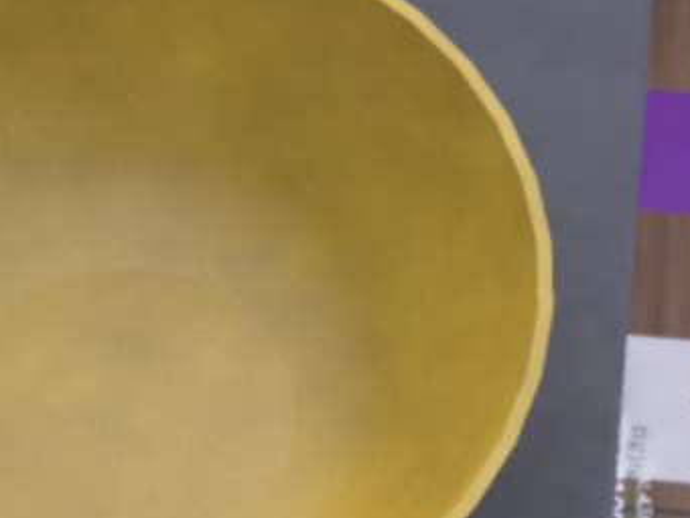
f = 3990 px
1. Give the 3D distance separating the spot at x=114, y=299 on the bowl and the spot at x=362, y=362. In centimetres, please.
6 centimetres
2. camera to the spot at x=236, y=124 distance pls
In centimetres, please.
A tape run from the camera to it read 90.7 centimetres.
90.7 centimetres
